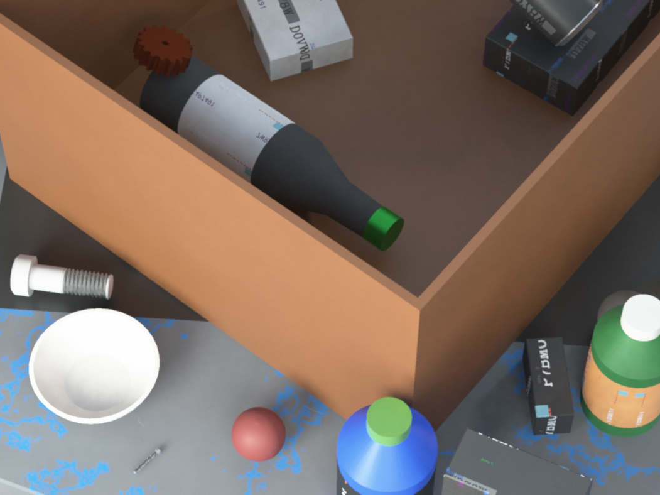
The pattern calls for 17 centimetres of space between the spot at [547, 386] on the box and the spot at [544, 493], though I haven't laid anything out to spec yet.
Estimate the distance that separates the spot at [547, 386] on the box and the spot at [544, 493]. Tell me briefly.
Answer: I'd say 20 centimetres.
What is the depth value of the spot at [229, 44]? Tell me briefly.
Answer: 169 centimetres.
